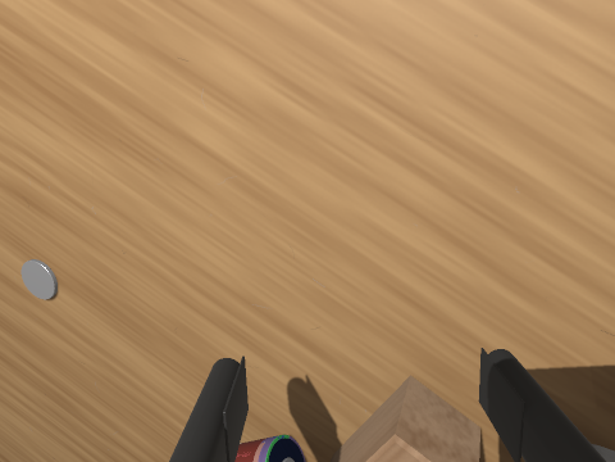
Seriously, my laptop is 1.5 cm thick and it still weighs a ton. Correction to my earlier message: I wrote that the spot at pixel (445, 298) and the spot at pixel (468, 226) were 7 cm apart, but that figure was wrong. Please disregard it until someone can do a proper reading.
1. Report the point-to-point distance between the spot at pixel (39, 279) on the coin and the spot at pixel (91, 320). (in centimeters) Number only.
2.9
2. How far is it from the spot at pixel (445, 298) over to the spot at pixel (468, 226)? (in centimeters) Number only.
2.5
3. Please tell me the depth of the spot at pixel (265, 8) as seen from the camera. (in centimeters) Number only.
13.4
